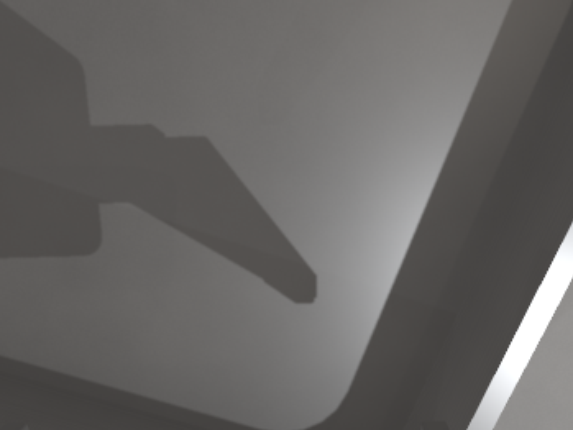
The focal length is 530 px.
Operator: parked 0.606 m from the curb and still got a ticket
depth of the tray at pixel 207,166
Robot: 0.159 m
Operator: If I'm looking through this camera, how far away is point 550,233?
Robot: 0.133 m
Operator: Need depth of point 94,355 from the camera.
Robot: 0.171 m
